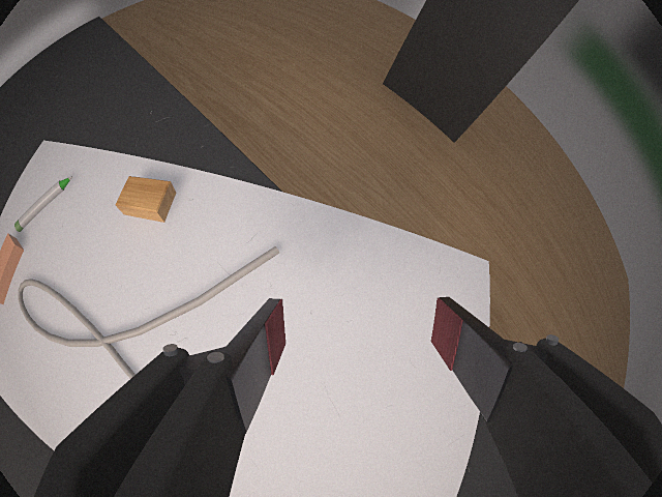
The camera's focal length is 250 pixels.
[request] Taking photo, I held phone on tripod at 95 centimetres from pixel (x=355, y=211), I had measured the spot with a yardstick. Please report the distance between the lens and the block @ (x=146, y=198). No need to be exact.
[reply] About 16 centimetres.
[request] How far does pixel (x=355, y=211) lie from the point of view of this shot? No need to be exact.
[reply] 95 centimetres.
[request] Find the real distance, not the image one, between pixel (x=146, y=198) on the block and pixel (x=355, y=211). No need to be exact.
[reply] About 83 centimetres.
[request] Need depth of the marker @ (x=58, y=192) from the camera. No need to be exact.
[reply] About 14 centimetres.
